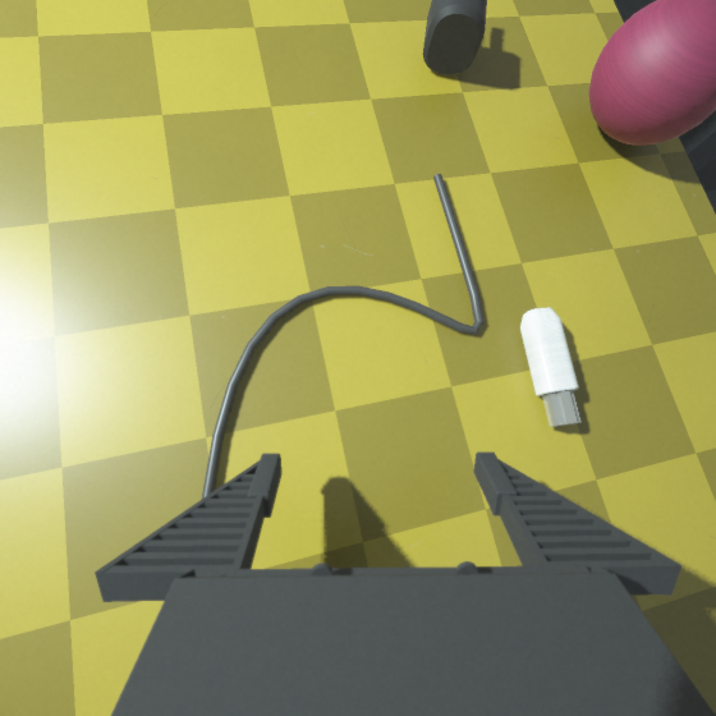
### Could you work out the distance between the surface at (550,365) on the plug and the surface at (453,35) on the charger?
18.3 centimetres

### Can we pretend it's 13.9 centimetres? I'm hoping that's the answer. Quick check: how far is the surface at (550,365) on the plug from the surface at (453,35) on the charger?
18.3 centimetres

